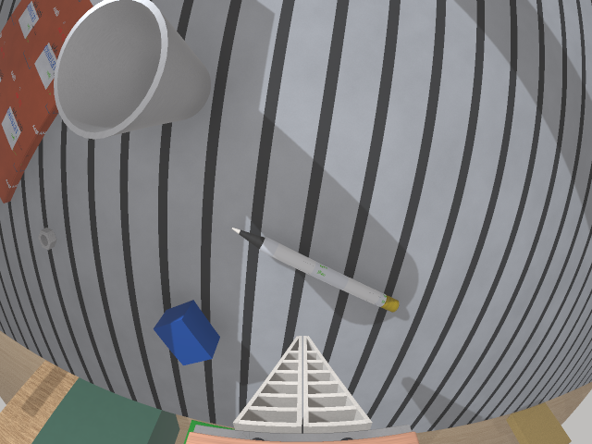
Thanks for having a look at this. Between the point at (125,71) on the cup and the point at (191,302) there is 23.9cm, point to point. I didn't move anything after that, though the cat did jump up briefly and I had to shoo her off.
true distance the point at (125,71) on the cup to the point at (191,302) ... 23.9cm
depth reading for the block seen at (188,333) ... 25.9cm
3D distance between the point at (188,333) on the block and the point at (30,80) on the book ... 36.1cm
